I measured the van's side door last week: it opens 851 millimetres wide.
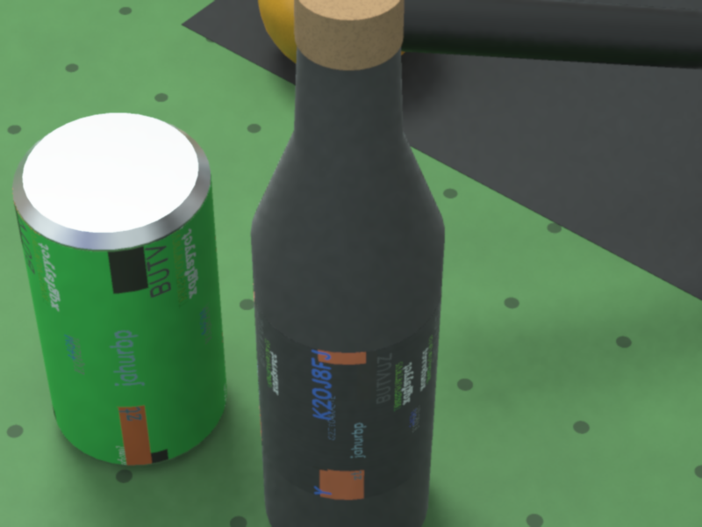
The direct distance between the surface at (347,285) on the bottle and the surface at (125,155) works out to 111 millimetres.
